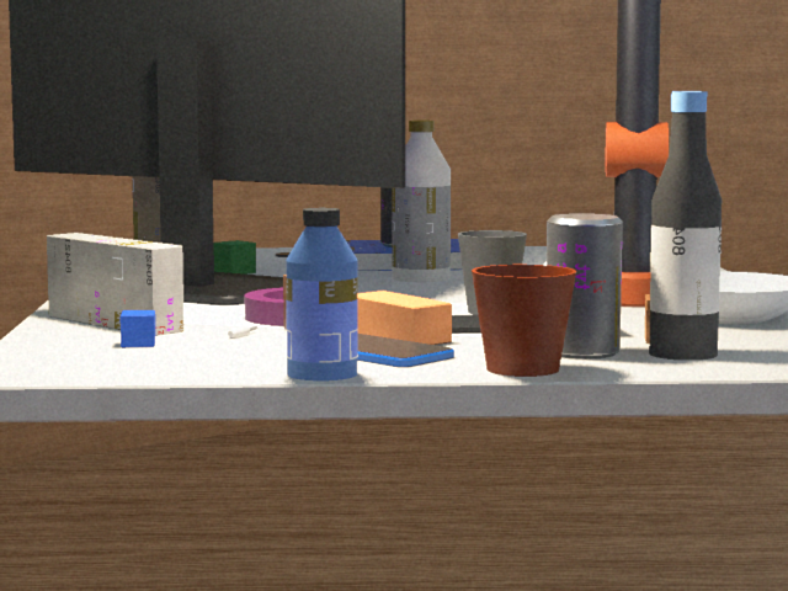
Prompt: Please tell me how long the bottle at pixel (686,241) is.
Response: About 0.23 m, I think.

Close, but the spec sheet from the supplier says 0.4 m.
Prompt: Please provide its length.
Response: The answer is 0.4 m.

